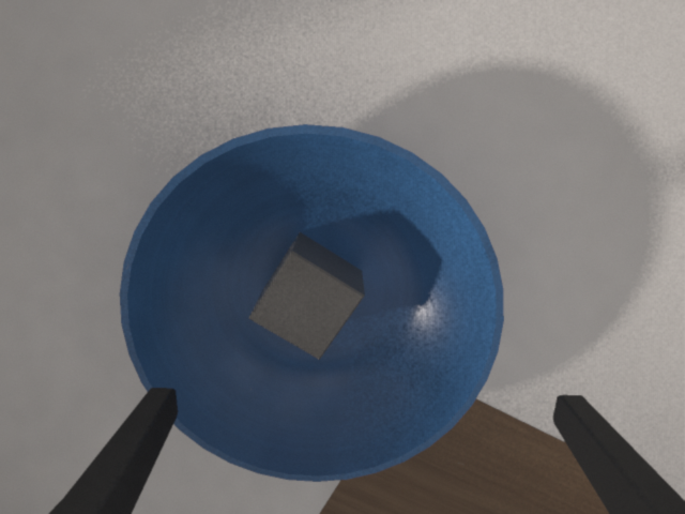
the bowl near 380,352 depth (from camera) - 0.22 meters
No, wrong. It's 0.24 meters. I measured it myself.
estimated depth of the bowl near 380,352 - 0.24 meters
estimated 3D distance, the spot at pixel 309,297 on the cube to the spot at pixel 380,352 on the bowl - 0.06 meters
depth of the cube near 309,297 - 0.2 meters
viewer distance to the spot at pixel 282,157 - 0.19 meters
